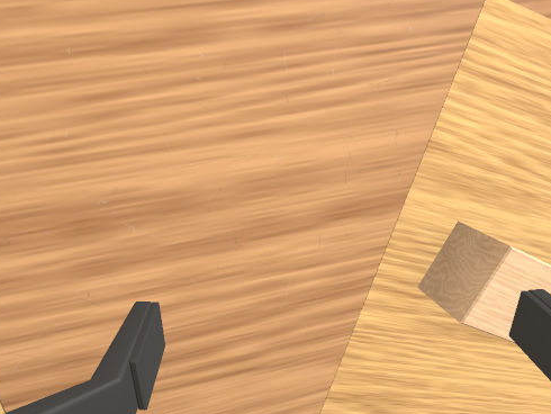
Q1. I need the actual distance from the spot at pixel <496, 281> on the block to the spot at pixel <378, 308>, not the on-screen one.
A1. about 5.7 cm

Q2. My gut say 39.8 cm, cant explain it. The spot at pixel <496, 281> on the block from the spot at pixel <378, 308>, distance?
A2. about 5.7 cm

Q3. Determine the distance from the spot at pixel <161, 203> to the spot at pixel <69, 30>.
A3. about 7.1 cm

